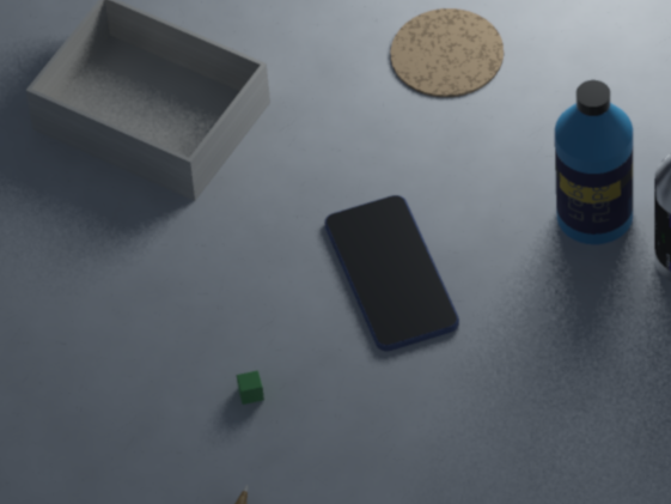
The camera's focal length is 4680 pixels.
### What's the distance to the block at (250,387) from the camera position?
4.03 metres

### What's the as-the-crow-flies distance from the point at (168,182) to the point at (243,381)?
0.24 metres

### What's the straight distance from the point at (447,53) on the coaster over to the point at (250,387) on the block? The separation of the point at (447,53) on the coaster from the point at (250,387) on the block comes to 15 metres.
I think there's been a mix-up: it looks like 0.42 metres, not 15 metres.

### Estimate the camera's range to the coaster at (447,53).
4.26 metres

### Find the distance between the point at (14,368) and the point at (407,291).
0.35 metres

